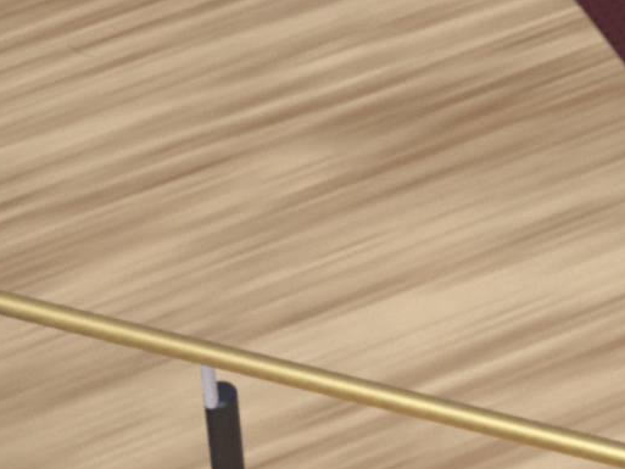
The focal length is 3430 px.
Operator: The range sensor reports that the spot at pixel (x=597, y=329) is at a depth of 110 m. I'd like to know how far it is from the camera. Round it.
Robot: I think there's been a mix-up: it looks like 110 cm, not 110 m.
